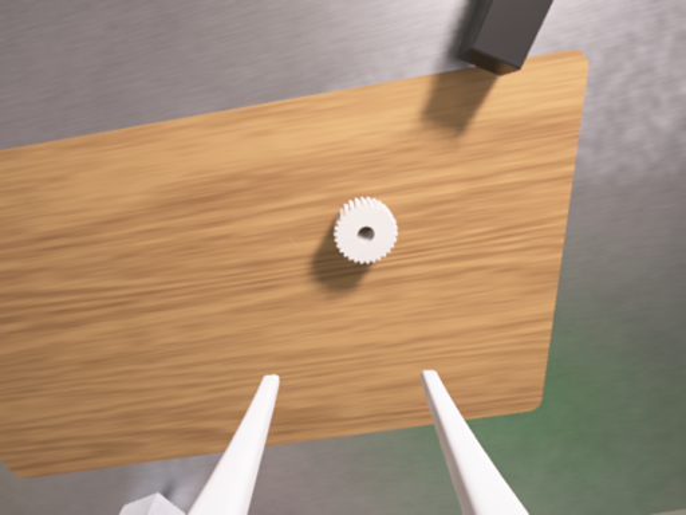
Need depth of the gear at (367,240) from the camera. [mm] Approximately 196 millimetres.
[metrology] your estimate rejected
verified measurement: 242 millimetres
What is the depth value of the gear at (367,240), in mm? That's 242 millimetres.
